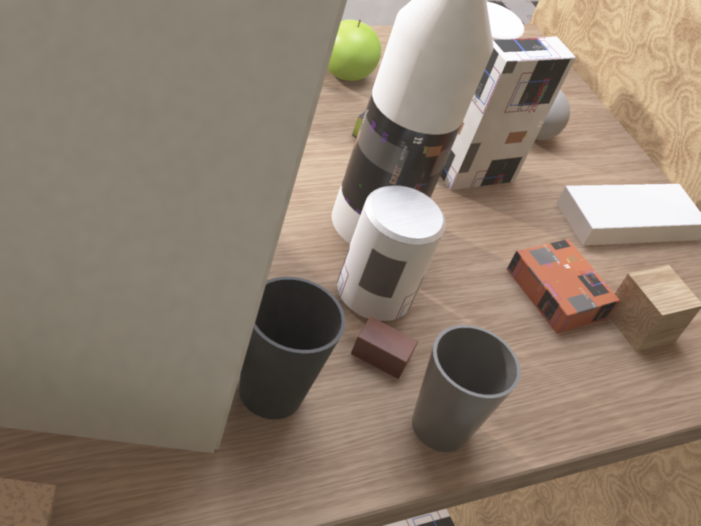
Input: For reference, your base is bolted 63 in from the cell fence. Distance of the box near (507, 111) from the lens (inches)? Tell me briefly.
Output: The range from the camera to the box near (507, 111) is 39.6 in.
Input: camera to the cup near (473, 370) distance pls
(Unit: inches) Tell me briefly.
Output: The distance from the camera to the cup near (473, 370) is 32.2 in.
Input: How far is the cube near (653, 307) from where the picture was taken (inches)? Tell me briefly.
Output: The cube near (653, 307) has a depth from the camera of 36.7 in.
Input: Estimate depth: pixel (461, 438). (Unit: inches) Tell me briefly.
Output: The distance between the lens and pixel (461, 438) is 31.4 in.
